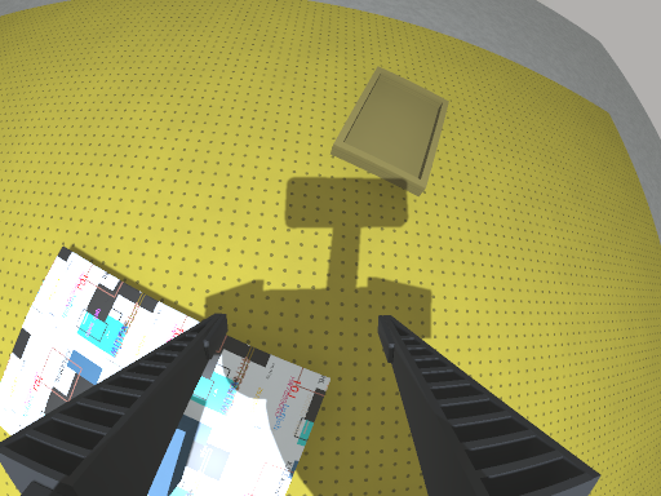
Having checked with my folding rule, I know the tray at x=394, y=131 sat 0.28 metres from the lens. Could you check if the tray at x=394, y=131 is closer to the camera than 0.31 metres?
Yep.

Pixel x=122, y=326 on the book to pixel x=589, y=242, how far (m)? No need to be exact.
Around 0.42 metres.

